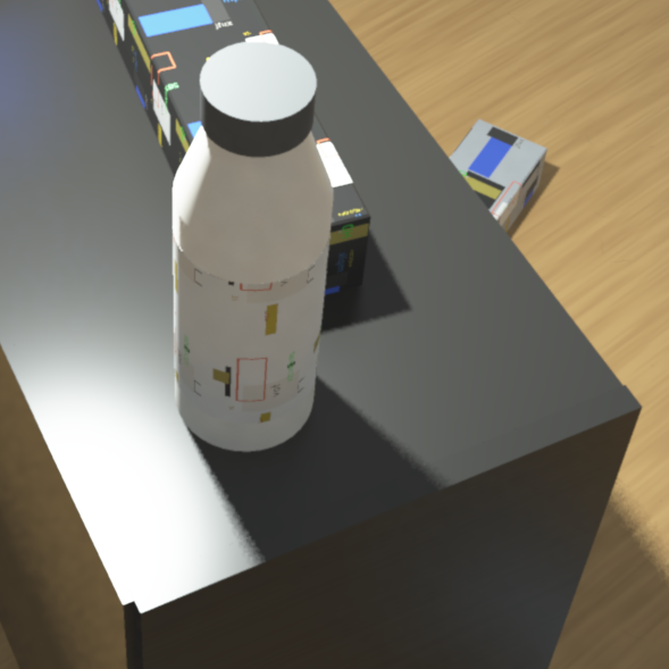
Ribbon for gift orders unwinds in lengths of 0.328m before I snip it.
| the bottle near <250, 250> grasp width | 0.043m. |
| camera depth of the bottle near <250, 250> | 0.433m. |
